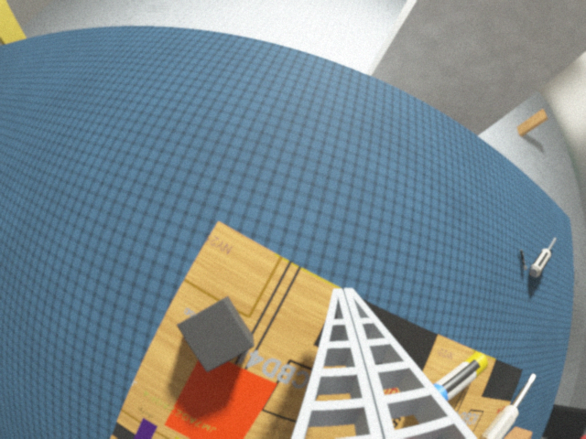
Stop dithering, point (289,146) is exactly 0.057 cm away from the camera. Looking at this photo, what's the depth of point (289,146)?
Roughly 16.1 cm. The 0.057 cm figure must have the wrong number or unit.
